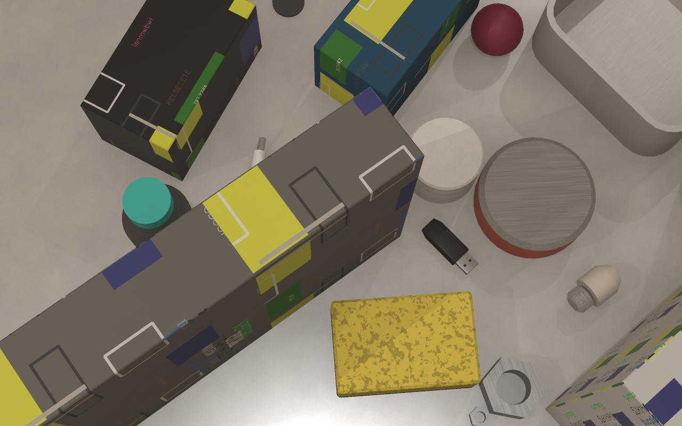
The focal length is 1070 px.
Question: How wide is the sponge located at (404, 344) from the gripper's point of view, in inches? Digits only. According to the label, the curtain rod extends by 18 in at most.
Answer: 2.6

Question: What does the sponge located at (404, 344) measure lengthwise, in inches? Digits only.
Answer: 3.9

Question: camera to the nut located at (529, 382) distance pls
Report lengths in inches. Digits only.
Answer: 29.7

